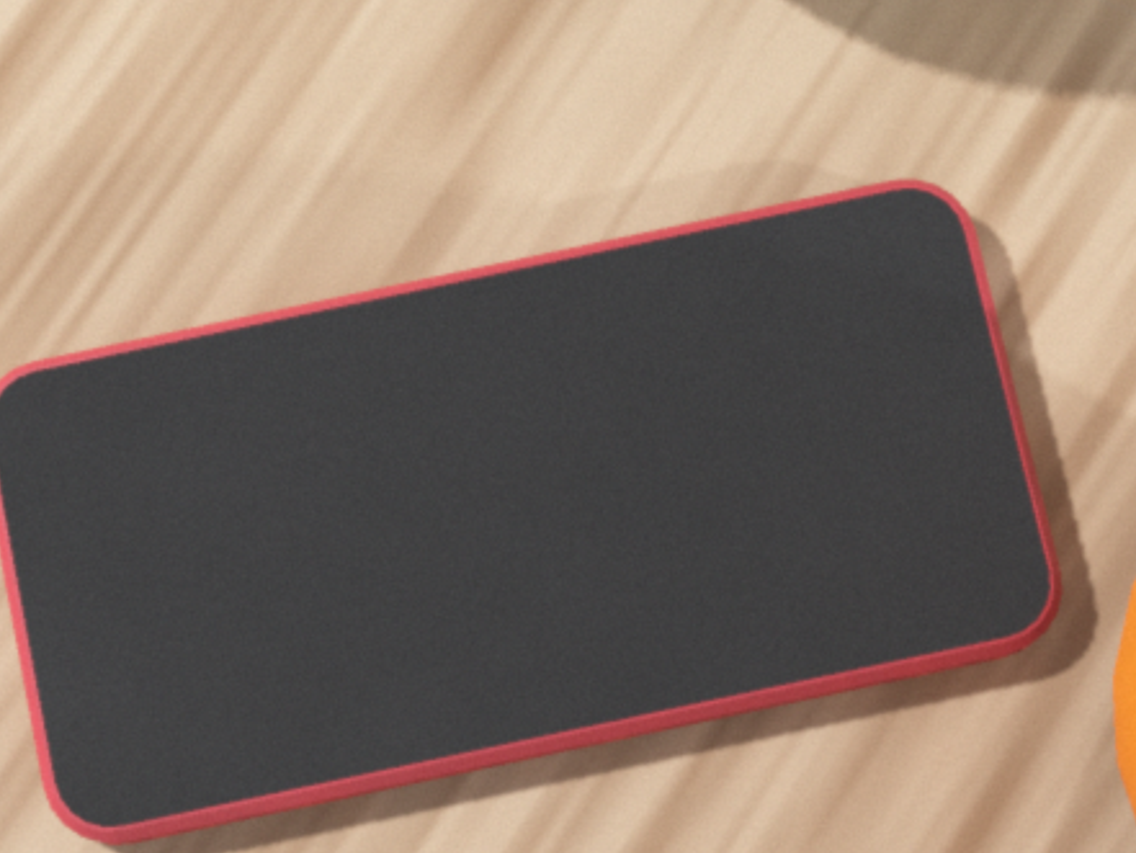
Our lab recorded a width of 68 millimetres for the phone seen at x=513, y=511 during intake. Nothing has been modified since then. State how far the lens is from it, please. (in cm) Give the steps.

Real size ≈ 6.8 cm (given)
Edge pixels: (466, 272), (566, 749)
Size in the image = sqrt((566 - 466)^2 + (749 - 272)^2) = 487 px
Focal length ≈ 2080 px
Depth = focal length * real size / size in the image = 2080 * 6.8 / 487 = 29.0 cm
